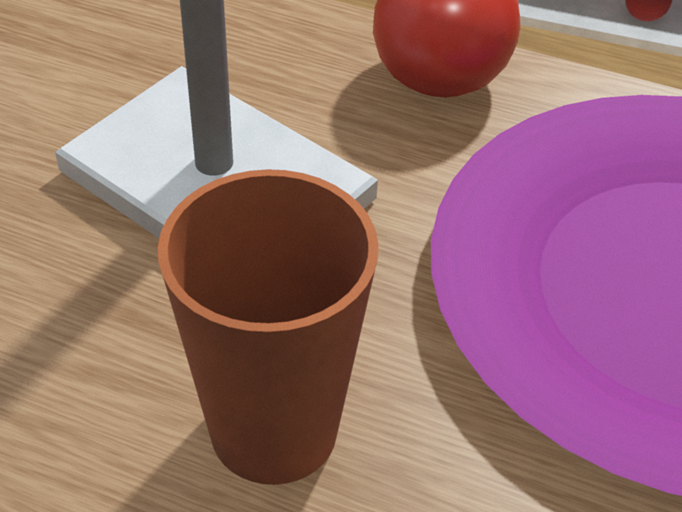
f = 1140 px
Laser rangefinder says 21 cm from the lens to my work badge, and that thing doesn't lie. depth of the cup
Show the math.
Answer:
True size ≈ 6.1 cm
Edge pixels: (184, 351), (368, 296)
Size in the image = √((368 - 184)² + (351 - 296)²) = 192 px
Depth = focal length · true size / size in the image = 1140 · 6.1 / 192 = 36.2 cm
